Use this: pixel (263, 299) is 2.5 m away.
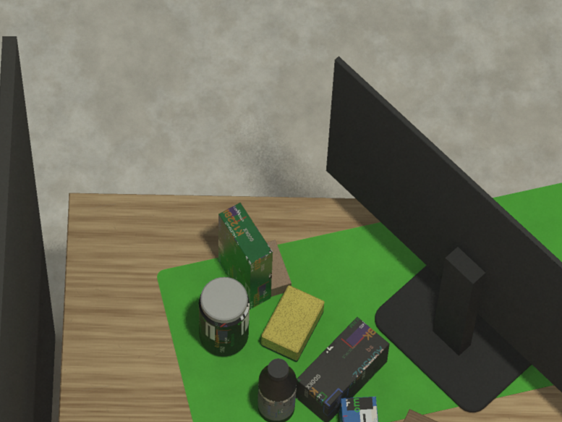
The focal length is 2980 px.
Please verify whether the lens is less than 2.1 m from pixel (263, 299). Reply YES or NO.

NO.

